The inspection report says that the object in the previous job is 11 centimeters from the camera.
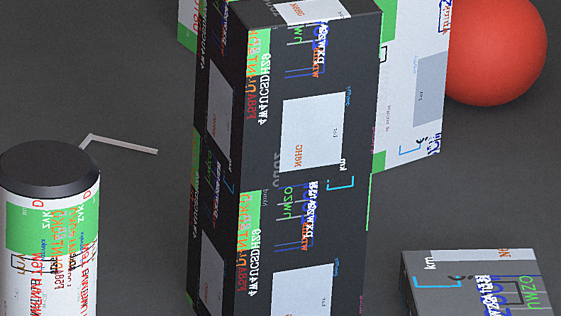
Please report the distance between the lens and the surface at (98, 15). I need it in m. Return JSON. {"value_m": 2.17}
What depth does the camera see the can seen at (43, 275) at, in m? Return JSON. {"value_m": 1.76}
